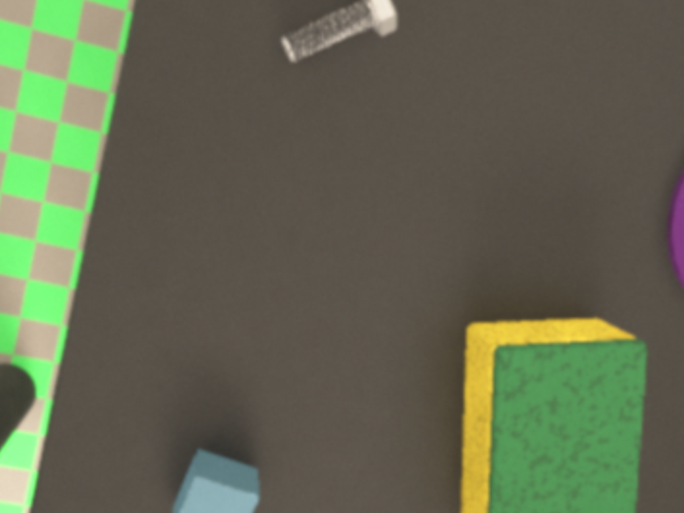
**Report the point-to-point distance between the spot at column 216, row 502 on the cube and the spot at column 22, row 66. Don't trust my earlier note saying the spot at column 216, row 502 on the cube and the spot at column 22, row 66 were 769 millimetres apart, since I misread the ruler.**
Approx. 976 millimetres

